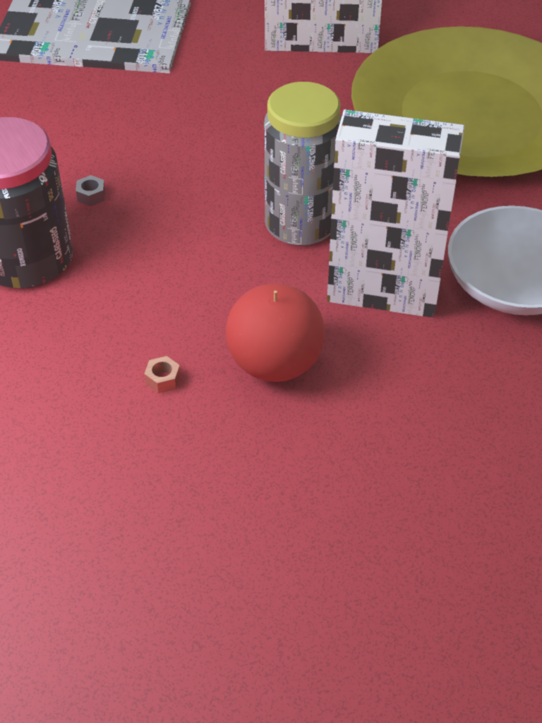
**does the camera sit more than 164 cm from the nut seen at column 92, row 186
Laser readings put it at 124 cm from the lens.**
no

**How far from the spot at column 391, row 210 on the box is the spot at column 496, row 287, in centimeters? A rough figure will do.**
Measured point to point, the spot at column 391, row 210 on the box and the spot at column 496, row 287 are 17 cm apart.

